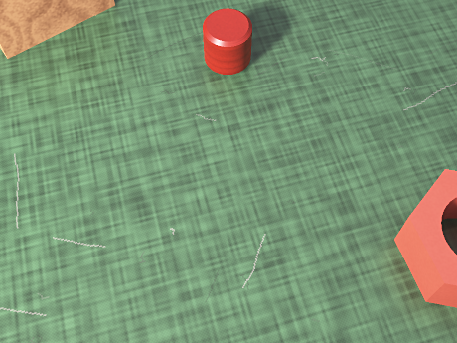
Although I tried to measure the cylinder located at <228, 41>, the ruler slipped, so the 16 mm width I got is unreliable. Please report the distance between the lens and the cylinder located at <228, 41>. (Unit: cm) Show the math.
Real size ≈ 1.8 cm
Endpoints: (204, 41), (250, 41)
Apparent size = 250 - 204 = 46 px
Focal length ≈ 600 px
Distance from the camera = focal length · real size / apparent size = 600 · 1.8 / 46 = 23.5 cm
